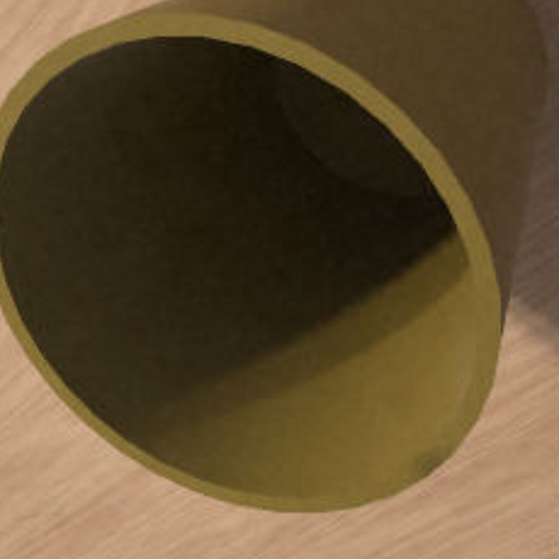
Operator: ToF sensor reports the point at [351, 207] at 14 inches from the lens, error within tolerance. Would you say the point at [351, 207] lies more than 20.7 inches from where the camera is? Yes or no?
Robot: no
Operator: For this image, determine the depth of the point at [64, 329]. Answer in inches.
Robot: 11.4
